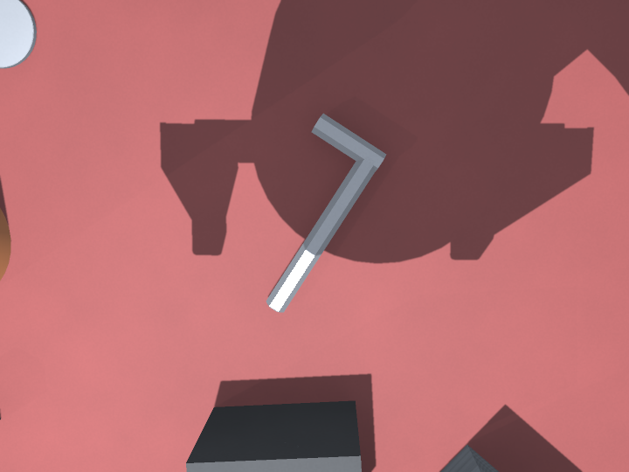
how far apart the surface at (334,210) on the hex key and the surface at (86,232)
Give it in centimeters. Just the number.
8.6
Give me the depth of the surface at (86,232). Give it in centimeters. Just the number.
19.3
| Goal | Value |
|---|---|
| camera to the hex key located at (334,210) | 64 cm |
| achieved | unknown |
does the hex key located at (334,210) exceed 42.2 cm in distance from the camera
No
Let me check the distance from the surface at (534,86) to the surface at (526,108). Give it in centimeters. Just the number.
0.7
